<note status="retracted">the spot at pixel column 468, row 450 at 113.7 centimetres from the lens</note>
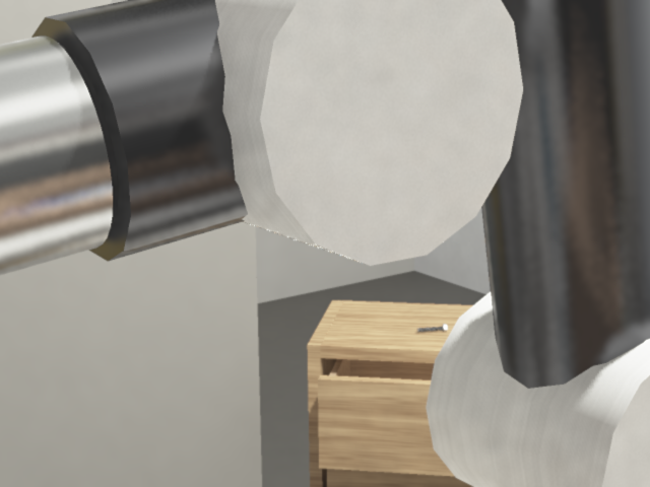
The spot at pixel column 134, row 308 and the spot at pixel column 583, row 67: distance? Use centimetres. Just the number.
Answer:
125.6
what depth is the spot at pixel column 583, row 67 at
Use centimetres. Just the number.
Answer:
45.5
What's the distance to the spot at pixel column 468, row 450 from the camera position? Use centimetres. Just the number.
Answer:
53.4
